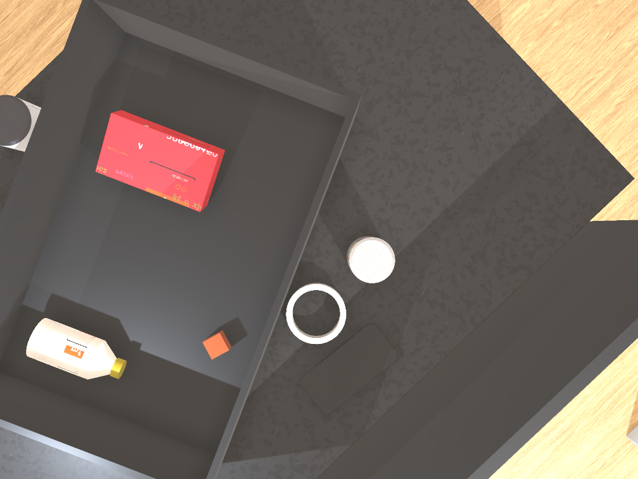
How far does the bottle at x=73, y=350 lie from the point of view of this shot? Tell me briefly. Roughly 107 cm.
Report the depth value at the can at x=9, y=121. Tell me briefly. Depth: 102 cm.
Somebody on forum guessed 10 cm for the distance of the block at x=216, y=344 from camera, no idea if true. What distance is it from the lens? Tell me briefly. That's 110 cm.
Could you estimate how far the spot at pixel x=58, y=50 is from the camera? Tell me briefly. Close to 208 cm.
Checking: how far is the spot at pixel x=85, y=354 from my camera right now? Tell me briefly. Estimated at 107 cm.
